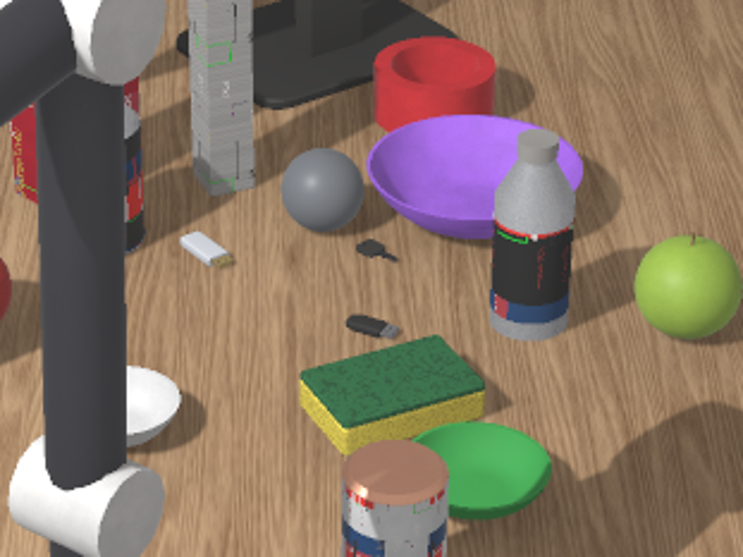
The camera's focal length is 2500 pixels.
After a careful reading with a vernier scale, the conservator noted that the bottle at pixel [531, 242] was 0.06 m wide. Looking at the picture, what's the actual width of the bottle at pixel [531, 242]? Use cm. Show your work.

Physical size ~ 6.0 cm (from the question)
Answer: 6.0 cm
